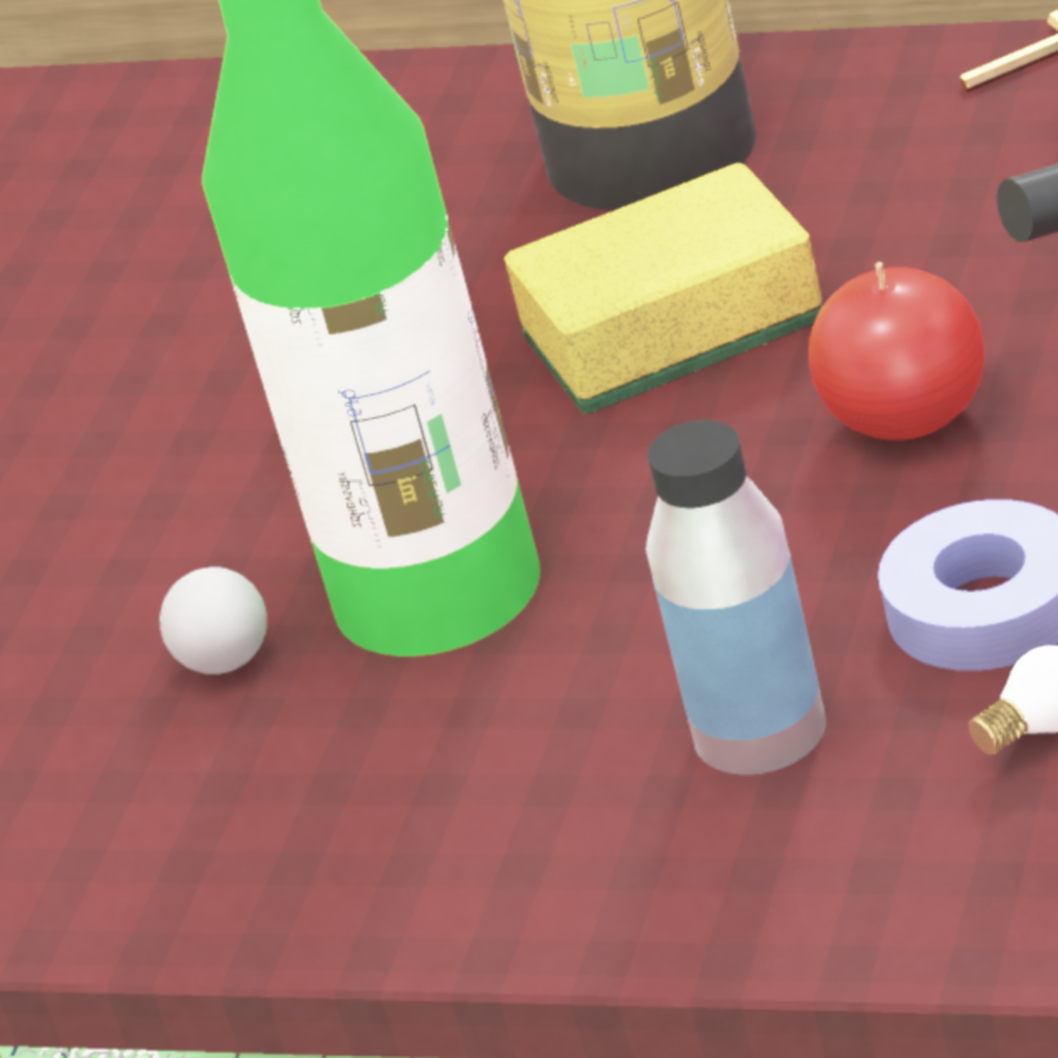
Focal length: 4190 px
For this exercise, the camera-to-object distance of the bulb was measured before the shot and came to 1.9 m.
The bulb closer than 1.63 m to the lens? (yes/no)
no
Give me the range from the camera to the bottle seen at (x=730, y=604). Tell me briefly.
1.88 m.
